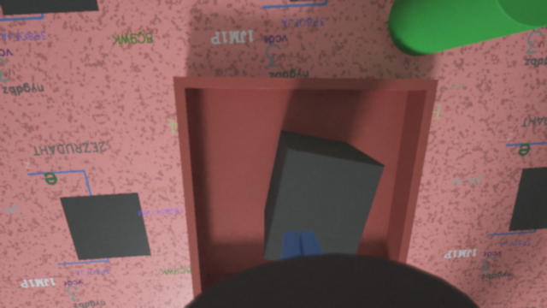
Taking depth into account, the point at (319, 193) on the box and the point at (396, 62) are 0.127 metres apart.
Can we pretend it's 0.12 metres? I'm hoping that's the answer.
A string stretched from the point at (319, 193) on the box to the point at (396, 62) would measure 0.127 metres.
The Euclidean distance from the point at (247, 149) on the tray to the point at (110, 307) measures 0.213 metres.
